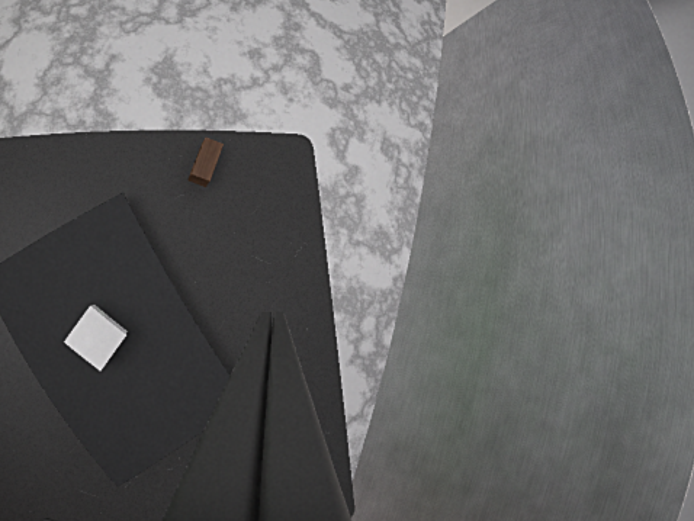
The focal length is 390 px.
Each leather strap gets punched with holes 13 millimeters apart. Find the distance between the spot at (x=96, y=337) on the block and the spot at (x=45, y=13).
approx. 377 millimeters
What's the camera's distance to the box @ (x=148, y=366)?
approx. 310 millimeters
